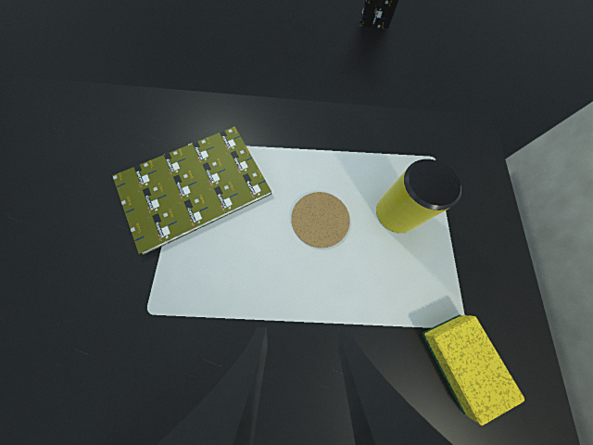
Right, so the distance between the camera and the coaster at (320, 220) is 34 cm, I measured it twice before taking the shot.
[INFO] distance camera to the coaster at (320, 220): 34 cm.
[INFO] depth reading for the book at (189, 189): 34 cm.
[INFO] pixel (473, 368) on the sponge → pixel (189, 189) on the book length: 43 cm.
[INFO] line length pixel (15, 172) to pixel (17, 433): 35 cm.
